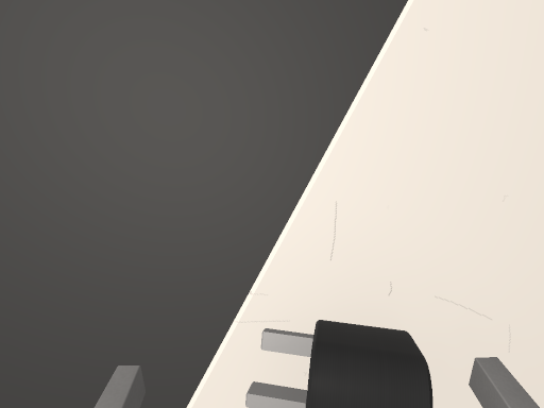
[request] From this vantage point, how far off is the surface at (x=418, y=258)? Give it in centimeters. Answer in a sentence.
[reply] Its depth is about 13.3 cm.
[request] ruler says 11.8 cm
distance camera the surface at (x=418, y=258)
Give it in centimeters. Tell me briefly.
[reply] 11.8 cm, going by the figure you gave.
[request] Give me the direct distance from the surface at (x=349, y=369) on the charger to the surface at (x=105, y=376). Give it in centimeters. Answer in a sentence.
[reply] I get 92 cm.
